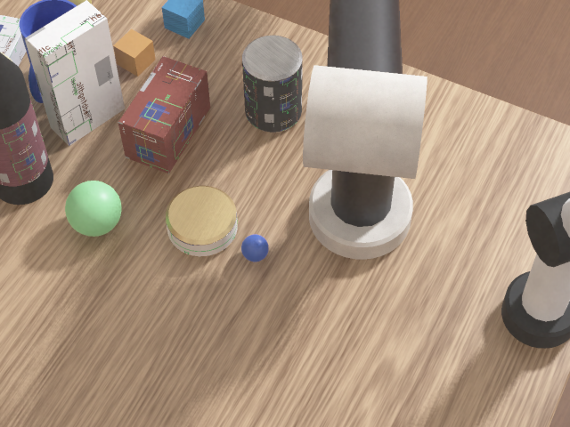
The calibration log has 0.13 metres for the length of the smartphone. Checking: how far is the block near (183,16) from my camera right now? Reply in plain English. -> The camera is 1.5 metres from the block near (183,16).
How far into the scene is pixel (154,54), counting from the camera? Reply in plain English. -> That's 1.51 metres.
